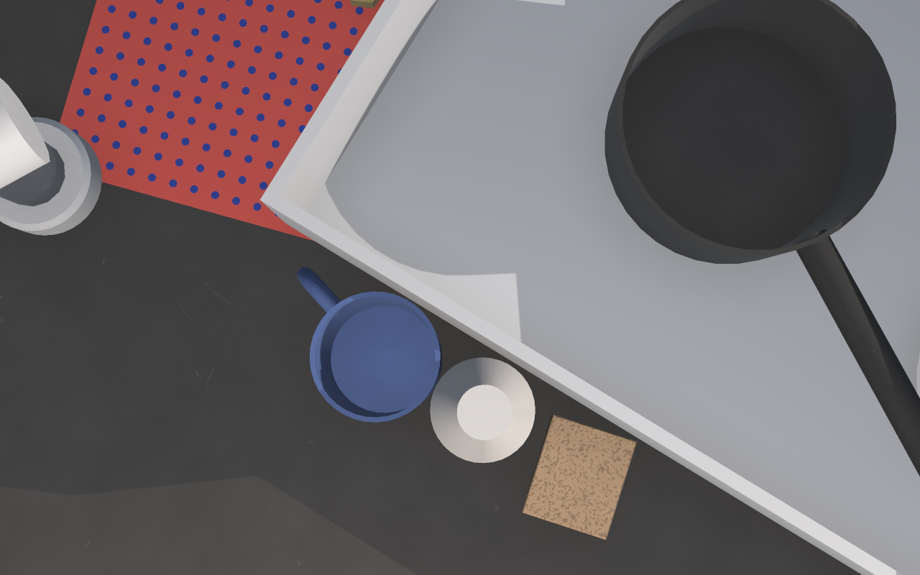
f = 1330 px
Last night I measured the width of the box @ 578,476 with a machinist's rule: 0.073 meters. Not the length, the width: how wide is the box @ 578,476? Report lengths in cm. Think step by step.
True size = 7.3 cm (given)
No estimate is needed, so the answer is 7.3 cm.
